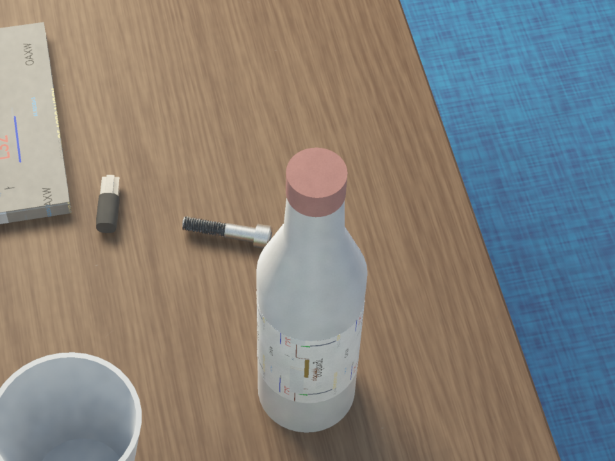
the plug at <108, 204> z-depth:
97.8 cm.
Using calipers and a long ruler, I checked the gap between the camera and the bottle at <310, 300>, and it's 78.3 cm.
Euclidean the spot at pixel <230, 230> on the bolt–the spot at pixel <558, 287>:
106.4 cm.
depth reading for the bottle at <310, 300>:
78.3 cm.
